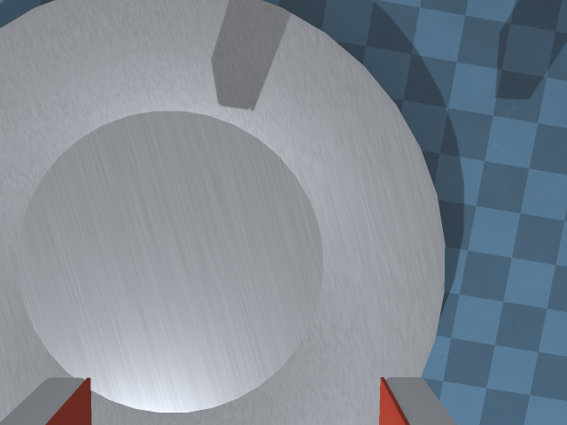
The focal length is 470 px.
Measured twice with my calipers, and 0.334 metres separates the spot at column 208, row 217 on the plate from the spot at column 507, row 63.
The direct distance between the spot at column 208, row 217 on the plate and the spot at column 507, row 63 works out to 0.334 metres.
